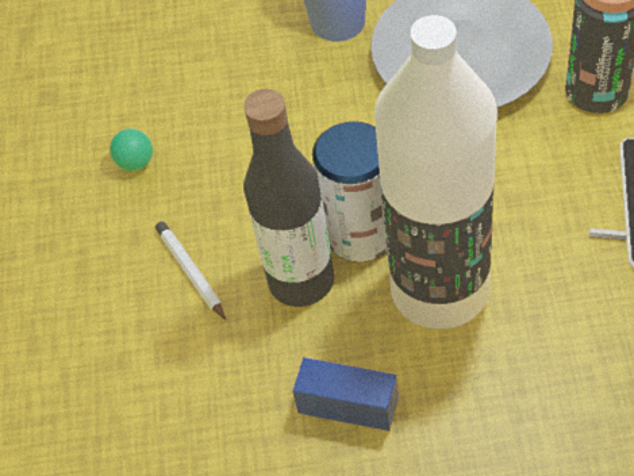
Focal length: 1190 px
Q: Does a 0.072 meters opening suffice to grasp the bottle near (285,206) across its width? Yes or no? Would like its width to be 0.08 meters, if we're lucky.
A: yes
